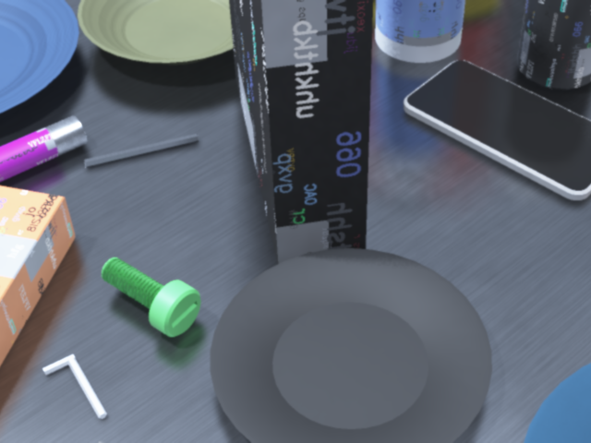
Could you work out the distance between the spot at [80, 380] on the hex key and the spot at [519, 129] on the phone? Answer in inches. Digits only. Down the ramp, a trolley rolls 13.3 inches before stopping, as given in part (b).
13.4
